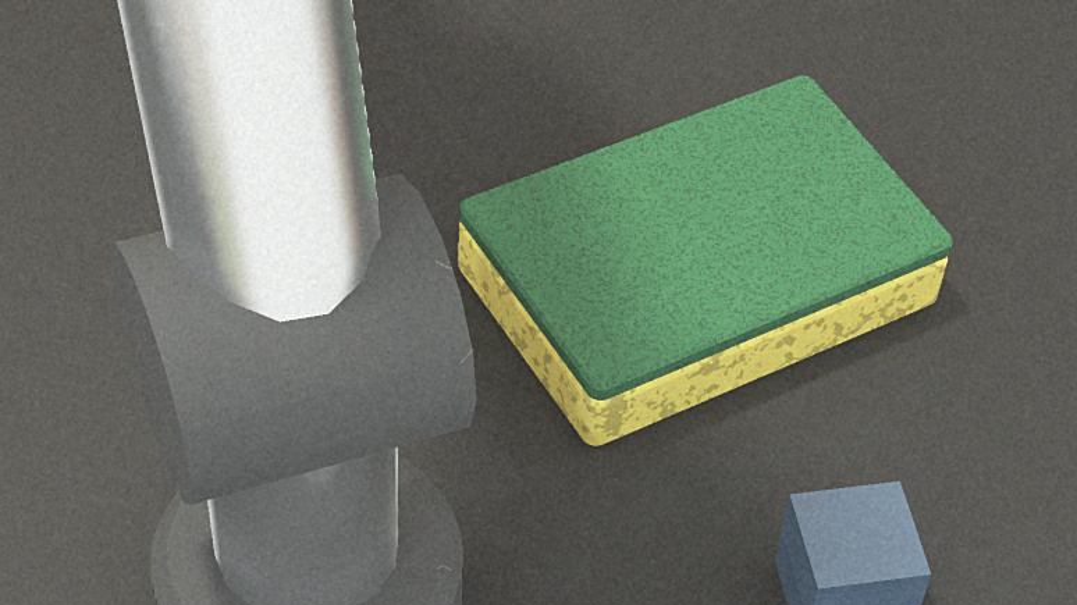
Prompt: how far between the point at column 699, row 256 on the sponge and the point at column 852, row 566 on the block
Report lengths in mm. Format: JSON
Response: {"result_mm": 104}

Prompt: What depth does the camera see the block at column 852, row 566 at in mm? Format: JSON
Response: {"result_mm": 522}

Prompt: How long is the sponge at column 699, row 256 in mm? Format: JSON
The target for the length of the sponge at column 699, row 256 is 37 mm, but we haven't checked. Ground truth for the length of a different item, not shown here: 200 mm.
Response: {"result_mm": 115}

